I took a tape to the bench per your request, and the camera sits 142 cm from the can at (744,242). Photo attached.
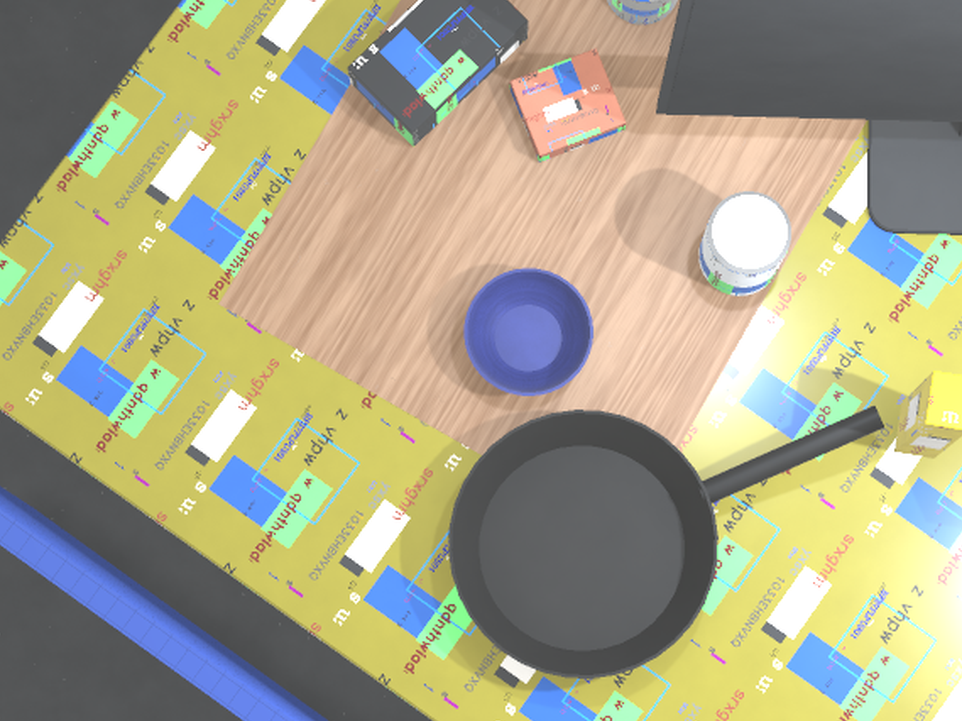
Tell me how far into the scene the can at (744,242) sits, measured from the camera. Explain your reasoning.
Depth = 142.0 cm (as stated)
Answer: 142.0 cm
